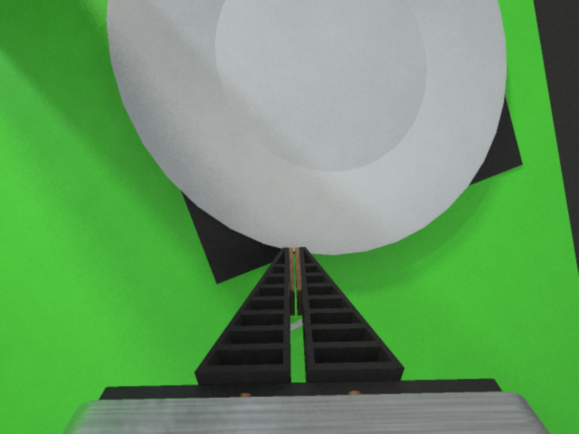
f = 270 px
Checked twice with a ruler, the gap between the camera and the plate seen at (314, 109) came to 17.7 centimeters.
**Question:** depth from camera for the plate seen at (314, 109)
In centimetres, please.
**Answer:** 17.7

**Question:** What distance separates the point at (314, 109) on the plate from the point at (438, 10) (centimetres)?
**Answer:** 11.6

